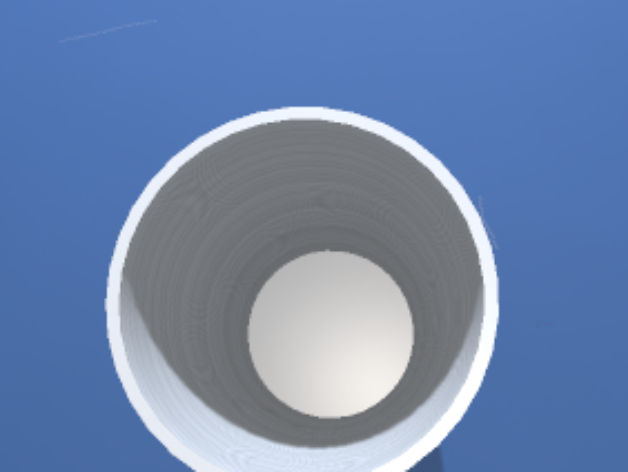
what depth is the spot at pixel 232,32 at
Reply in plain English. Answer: That's 30.4 centimeters.
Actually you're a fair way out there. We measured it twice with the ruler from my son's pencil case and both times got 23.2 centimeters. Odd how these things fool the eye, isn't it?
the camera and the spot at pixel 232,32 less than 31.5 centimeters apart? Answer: Yep
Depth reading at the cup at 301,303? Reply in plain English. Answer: The depth is 21.1 centimeters.
